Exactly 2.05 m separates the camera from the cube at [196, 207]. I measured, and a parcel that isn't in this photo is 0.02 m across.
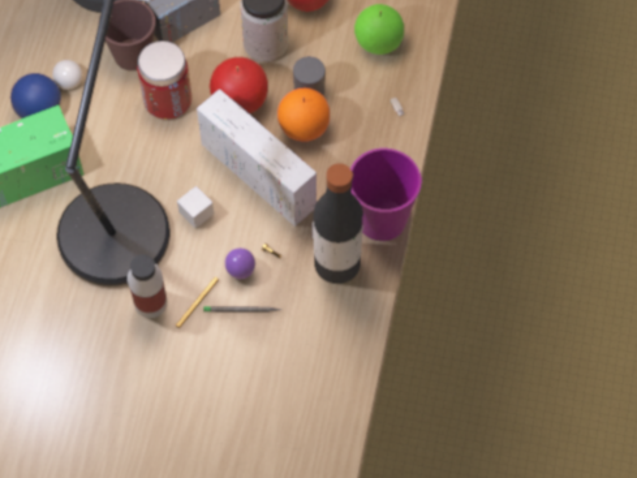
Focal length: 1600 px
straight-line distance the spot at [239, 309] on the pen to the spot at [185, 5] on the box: 0.43 m
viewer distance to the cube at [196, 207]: 2.05 m
